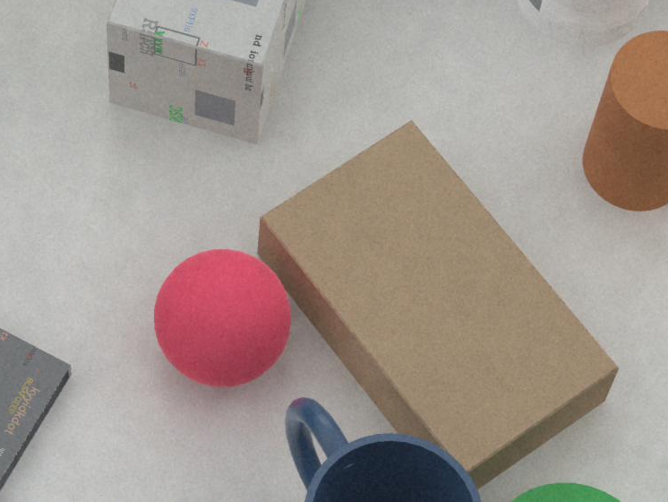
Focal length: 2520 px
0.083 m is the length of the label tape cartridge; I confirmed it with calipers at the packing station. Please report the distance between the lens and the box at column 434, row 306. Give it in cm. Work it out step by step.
Real size ~ 14.2 cm
Opposite edges: (322, 178), (544, 443)
Size in pixels = sqrt((544 - 322)**2 + (443 - 178)**2) = 346 px
Distance = focal length * real size / size in pixels = 2520 * 14.2 / 346 = 103.4 cm
